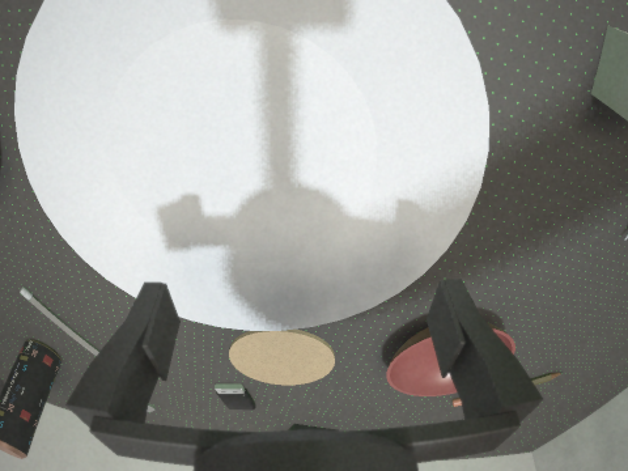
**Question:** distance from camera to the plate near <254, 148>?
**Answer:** The camera is 197 millimeters from the plate near <254, 148>.

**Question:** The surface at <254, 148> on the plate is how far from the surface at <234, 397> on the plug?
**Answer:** Estimated: 287 millimeters.

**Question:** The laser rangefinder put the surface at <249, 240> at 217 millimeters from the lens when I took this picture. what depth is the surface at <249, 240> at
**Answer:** 217 millimeters, going by the figure you gave.

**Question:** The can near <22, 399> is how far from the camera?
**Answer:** 267 millimeters from the camera.

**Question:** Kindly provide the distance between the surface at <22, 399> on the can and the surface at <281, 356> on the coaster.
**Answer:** It comes to 261 millimeters.

